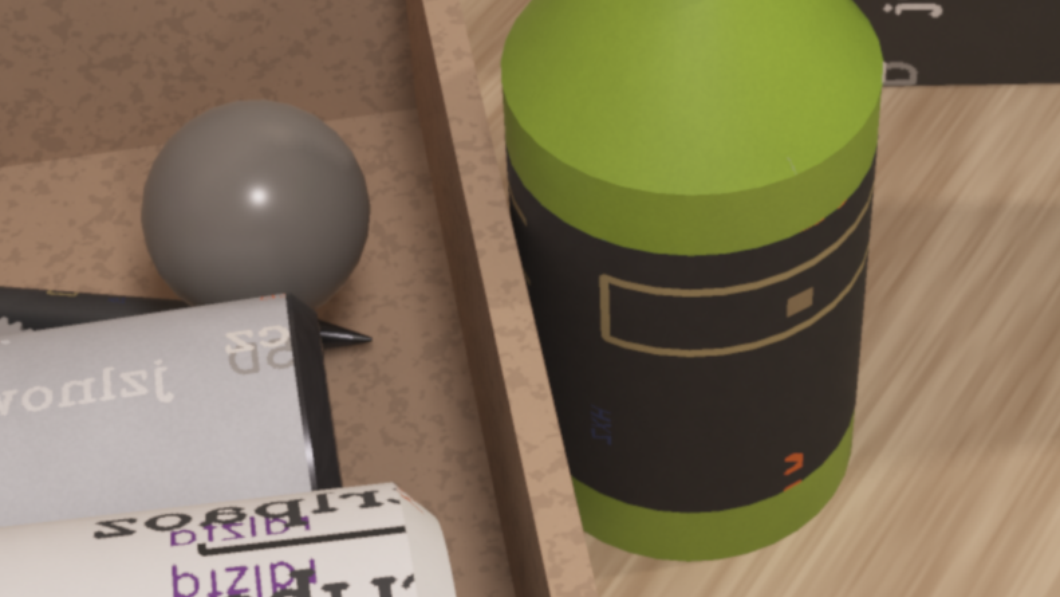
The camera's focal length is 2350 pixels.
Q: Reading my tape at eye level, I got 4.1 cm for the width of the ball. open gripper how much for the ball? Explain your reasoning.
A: Actual size ≈ 4.1 cm (given)
So the width is 4.1 cm.
